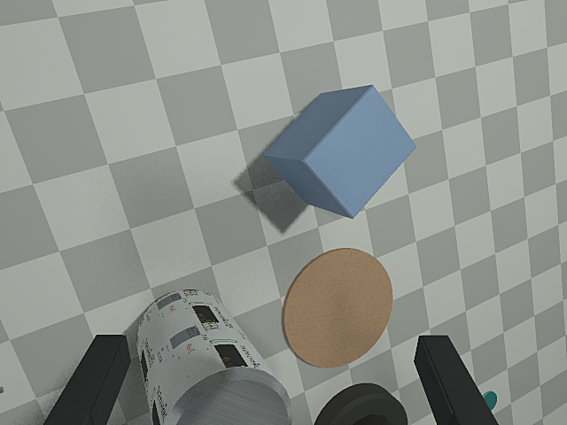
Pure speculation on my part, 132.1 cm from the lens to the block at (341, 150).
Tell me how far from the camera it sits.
Around 26.6 cm.

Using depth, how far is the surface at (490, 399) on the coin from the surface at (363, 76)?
35.6 cm

